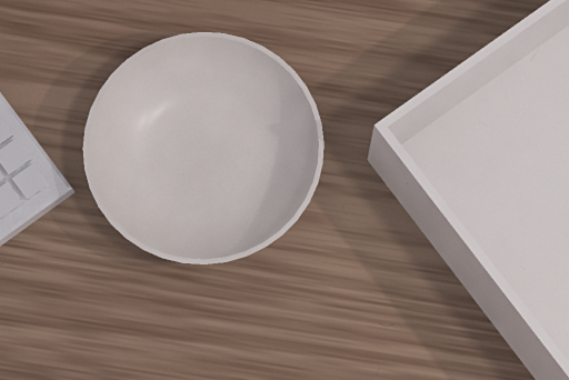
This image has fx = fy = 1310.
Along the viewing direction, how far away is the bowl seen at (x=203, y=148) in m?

0.805 m

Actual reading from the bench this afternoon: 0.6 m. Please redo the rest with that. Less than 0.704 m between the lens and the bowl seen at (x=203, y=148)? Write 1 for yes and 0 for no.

1

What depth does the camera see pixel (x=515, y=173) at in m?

0.597 m

